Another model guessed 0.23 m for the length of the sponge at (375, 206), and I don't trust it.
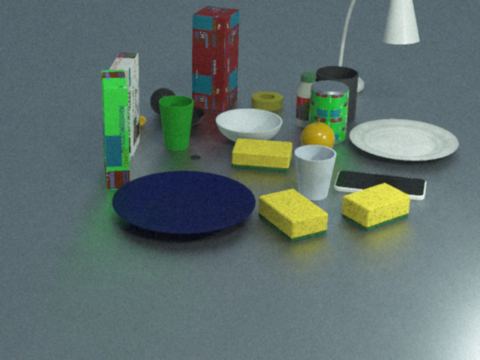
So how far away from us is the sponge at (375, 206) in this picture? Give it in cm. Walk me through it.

Actual span ≈ 11.5 cm
Endpoints: (343, 217), (409, 196)
Span in the image = √((409 - 343)² + (217 - 196)²) = 69 px
Focal length ≈ 1020 px
Depth = focal length × actual span / span in the image = 1020 × 11.5 / 69 = 170.0 cm
